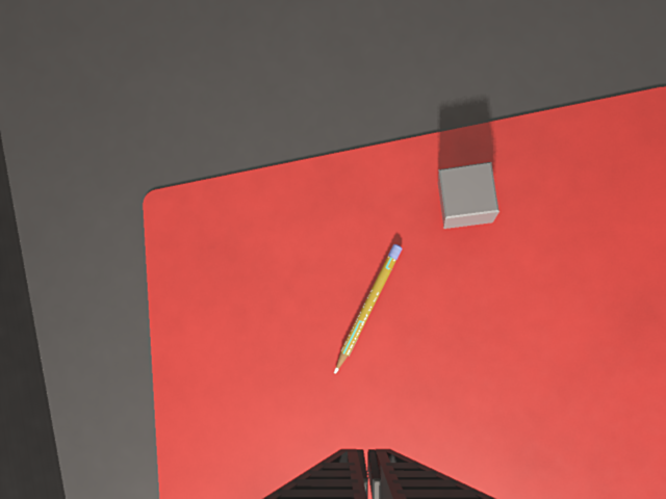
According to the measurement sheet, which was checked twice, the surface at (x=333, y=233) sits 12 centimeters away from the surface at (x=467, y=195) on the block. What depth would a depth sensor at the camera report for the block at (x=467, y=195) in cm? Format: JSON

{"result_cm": 36}

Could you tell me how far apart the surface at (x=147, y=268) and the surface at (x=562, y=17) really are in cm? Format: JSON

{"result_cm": 43.7}

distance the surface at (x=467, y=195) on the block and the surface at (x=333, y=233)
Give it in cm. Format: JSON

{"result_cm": 12}

